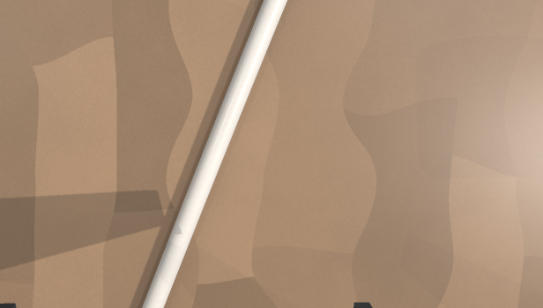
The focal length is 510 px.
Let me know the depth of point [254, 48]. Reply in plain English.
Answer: Close to 132 mm.
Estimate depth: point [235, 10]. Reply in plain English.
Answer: Somewhere near 136 mm.
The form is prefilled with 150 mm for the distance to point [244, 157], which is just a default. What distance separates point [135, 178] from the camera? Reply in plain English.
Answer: It's 141 mm away.
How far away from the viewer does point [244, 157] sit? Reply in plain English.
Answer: That's 143 mm.
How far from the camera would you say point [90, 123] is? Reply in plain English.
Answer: It's 138 mm away.
